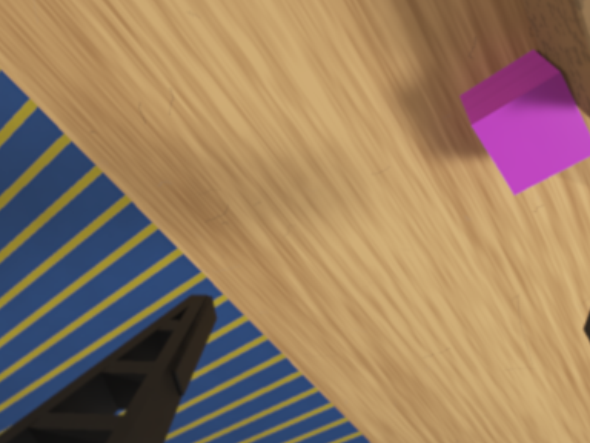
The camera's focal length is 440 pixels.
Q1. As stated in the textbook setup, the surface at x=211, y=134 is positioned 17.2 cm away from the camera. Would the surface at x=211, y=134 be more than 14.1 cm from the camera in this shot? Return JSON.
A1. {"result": true}

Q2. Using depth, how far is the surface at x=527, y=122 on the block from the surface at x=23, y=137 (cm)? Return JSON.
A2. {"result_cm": 18.5}

